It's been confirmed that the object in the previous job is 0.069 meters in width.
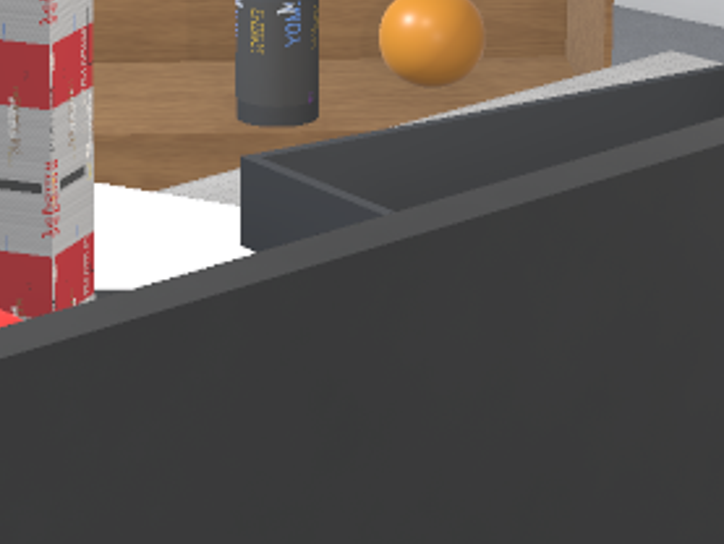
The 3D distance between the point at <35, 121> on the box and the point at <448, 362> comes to 0.63 meters.
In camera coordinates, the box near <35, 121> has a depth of 1.94 meters.
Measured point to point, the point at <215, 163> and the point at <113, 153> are 0.08 meters apart.
